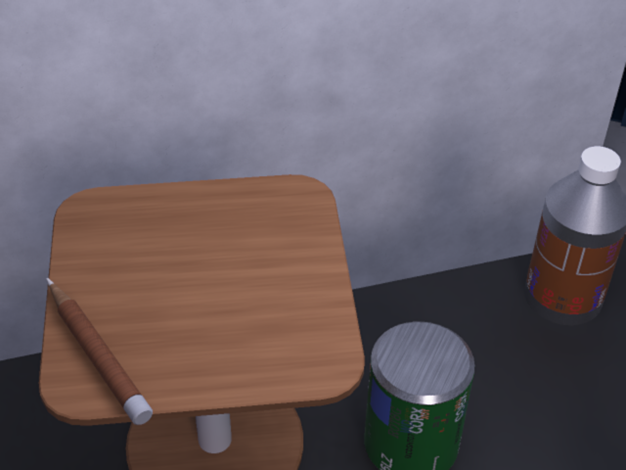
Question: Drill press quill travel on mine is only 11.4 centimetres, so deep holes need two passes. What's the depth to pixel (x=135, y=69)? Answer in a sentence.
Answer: Relative to the camera, pixel (x=135, y=69) sits at a depth of 109.8 centimetres.

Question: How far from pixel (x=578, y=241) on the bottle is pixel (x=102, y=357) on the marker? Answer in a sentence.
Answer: Measured point to point, pixel (x=102, y=357) on the marker and pixel (x=578, y=241) on the bottle are 40.6 centimetres apart.

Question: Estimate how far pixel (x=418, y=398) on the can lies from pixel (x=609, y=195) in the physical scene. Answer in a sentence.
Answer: The distance from pixel (x=418, y=398) on the can to pixel (x=609, y=195) is 24 centimetres.

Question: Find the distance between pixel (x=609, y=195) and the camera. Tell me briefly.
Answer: The depth of pixel (x=609, y=195) is 82.2 centimetres.

